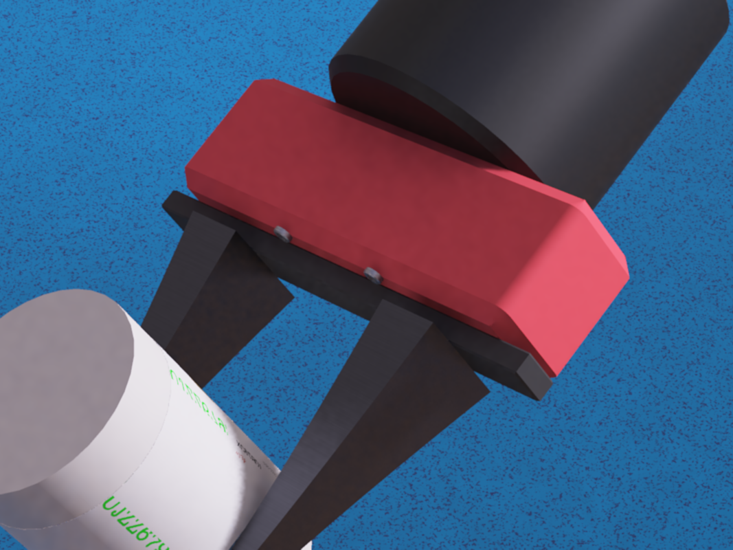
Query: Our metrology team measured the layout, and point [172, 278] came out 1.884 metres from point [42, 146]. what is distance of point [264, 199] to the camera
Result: Depth: 0.53 metres.
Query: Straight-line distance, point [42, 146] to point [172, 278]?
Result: That's given as 1.884 metres.
